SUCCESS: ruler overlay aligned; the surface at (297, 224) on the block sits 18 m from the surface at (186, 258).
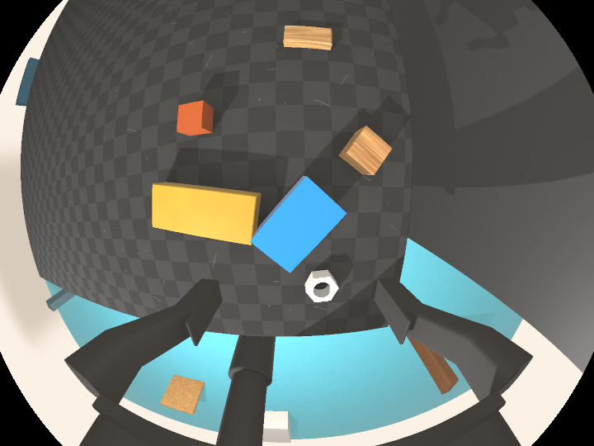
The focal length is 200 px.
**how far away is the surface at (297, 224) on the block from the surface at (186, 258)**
I think there's been a mix-up: it looks like 18 cm, not 18 m.

